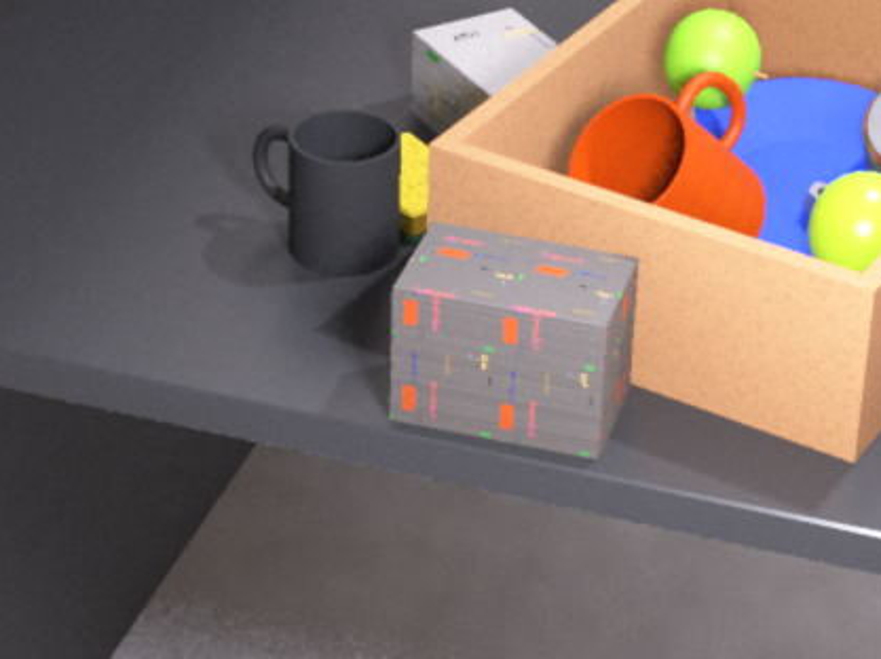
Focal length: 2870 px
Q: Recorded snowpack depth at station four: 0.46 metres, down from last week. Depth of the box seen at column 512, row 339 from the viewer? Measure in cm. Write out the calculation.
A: Physical size ~ 14.5 cm
Endpoints: (392, 318), (631, 361)
Size in pixels = sqrt((631 - 392)**2 + (361 - 318)**2) = 243 px
Distance = focal length * physical size / size in pixels = 2870 * 14.5 / 243 = 171.3 cm
